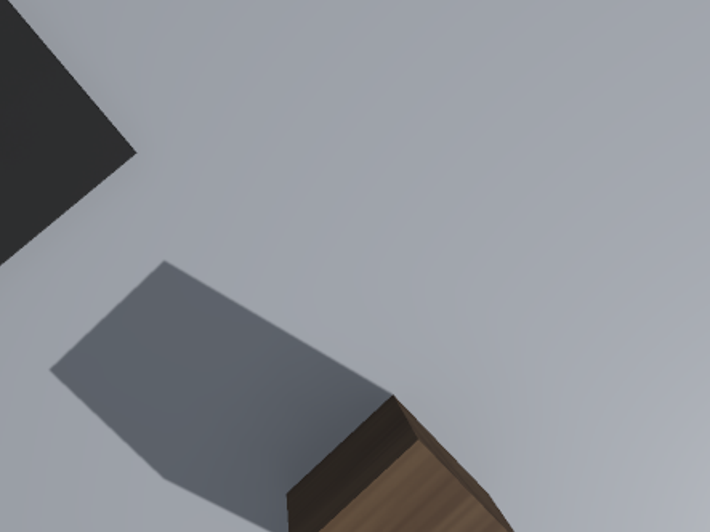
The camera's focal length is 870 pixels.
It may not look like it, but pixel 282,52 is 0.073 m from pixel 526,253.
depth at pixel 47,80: 0.187 m
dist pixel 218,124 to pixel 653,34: 0.102 m
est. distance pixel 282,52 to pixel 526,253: 0.073 m
